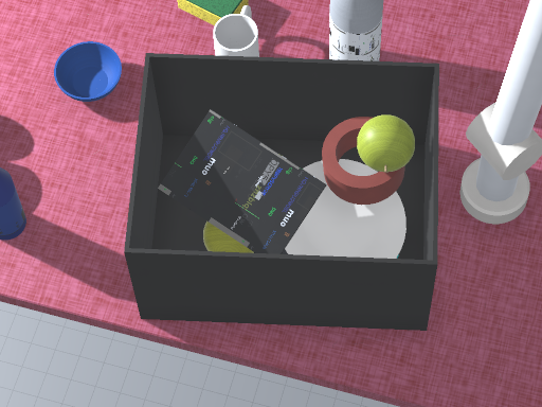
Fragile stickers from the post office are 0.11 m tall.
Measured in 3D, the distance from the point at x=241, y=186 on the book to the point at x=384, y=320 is 0.27 m.
